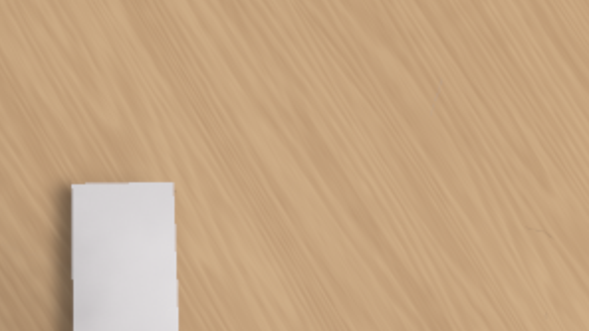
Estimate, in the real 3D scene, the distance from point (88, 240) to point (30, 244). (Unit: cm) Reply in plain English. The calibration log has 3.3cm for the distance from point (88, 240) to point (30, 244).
3.3 centimetres

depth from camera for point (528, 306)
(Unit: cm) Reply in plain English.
The depth is 29.1 centimetres.

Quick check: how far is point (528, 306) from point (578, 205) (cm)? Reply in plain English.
I get 5.6 centimetres.

